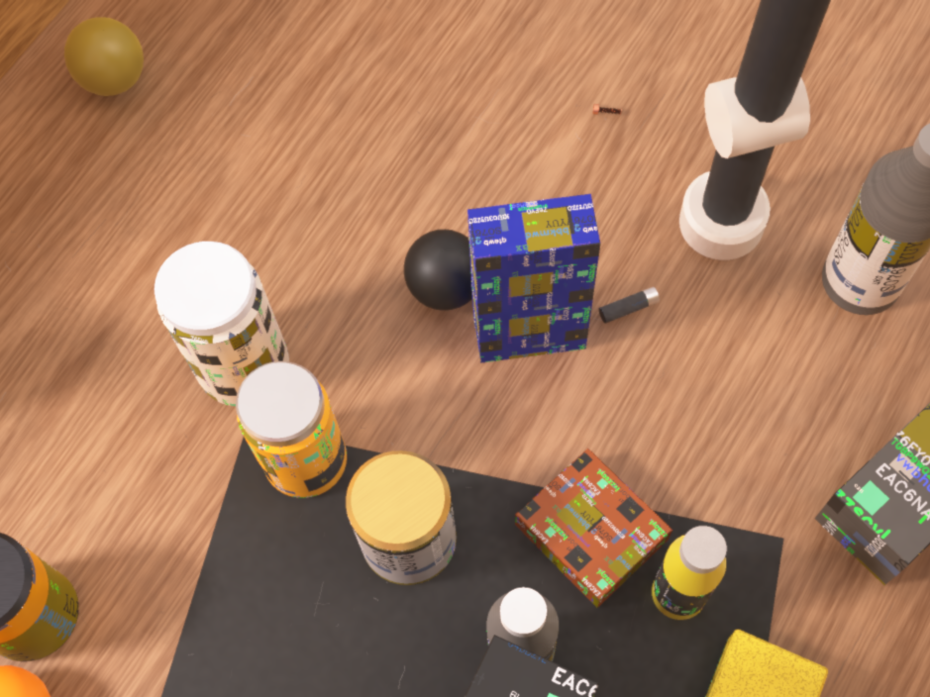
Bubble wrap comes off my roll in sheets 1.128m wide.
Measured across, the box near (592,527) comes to 0.093m.
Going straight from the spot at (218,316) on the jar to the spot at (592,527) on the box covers 0.319m.
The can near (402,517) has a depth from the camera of 0.888m.
